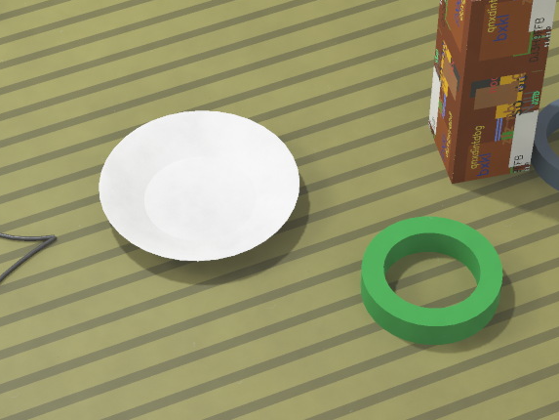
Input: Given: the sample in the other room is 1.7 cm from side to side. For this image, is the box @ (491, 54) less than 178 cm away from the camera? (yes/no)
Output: yes
